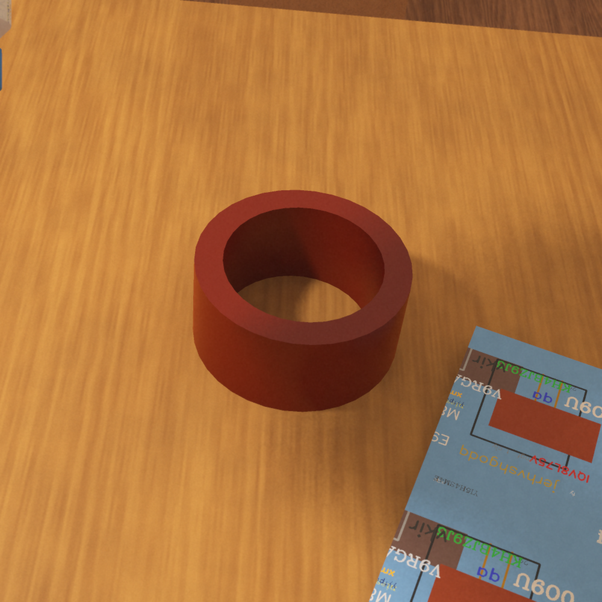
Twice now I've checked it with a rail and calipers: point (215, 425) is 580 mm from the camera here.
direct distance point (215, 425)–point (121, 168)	229 mm.
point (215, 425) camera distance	580 mm.
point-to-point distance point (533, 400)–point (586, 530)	85 mm.
